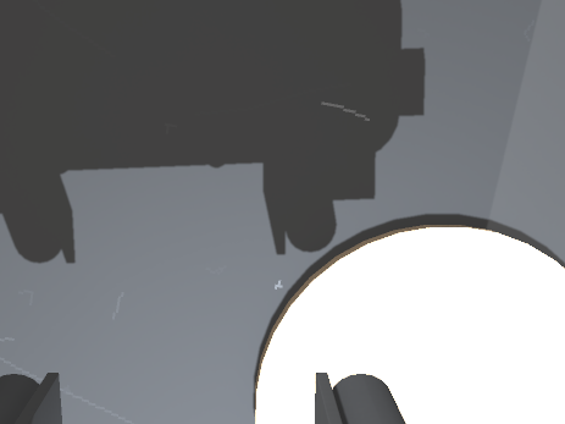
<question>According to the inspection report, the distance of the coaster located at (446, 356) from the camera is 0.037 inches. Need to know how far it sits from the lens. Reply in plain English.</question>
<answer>About 6.3 inches, going by the photo. Is 0.037 inches a typo?</answer>
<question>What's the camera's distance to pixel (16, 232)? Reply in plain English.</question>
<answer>Close to 5.8 inches.</answer>
